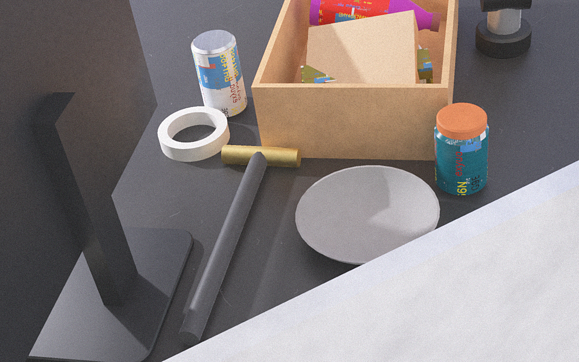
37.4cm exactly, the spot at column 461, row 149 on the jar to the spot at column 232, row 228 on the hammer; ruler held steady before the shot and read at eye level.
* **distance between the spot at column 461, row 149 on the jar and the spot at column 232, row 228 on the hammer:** 37.4cm
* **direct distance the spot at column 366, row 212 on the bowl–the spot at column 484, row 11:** 51.5cm
